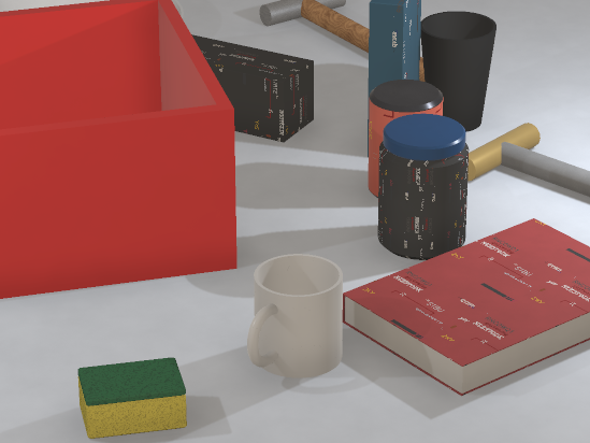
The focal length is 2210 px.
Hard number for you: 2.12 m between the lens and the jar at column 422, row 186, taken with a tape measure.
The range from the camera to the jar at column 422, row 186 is 2.12 m.
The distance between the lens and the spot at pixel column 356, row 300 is 2.03 m.
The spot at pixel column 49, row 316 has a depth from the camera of 2.07 m.
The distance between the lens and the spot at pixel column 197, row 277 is 2.13 m.
